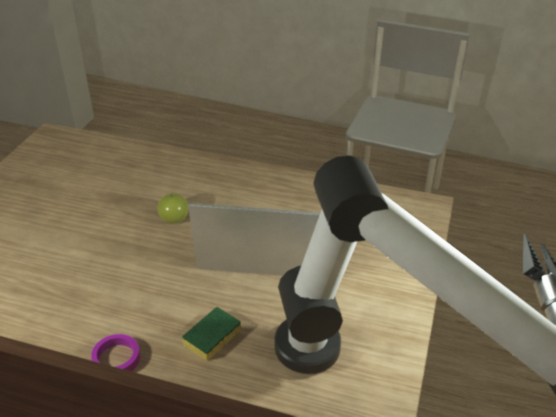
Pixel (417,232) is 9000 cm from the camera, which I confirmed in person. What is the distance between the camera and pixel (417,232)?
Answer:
About 113.9 cm, going by the photo. Is 9000 cm a typo?
